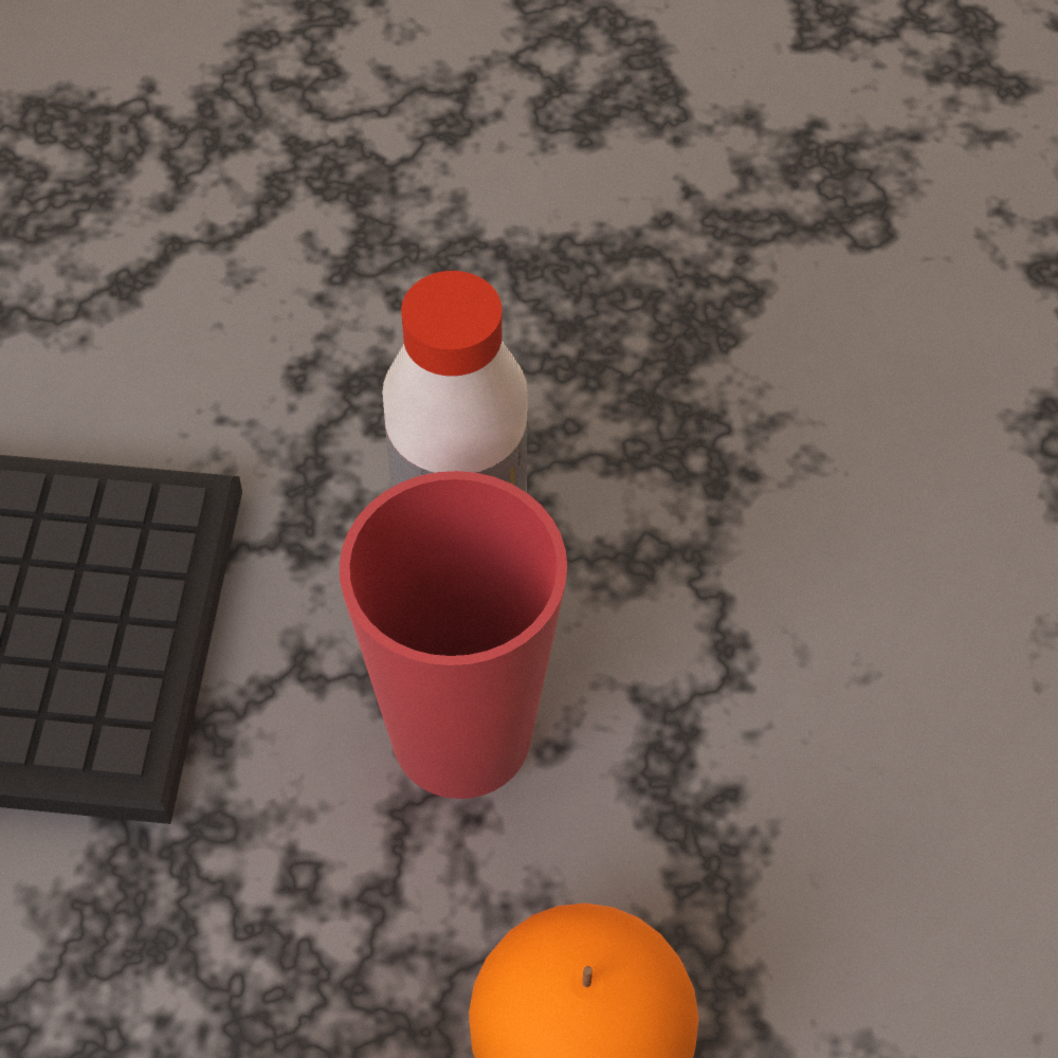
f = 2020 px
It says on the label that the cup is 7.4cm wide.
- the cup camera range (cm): 77.7
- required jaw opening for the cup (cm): 7.4
